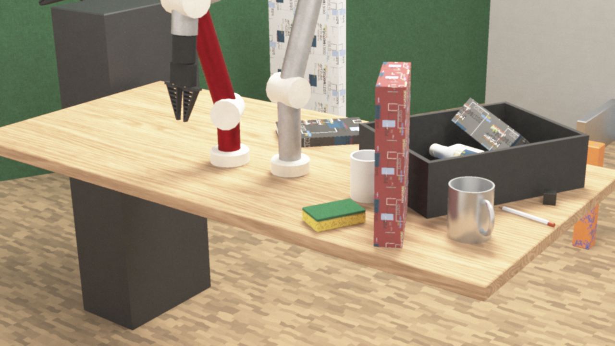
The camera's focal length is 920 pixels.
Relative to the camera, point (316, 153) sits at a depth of 2.26 m.
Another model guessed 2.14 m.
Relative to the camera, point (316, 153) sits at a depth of 2.26 m.
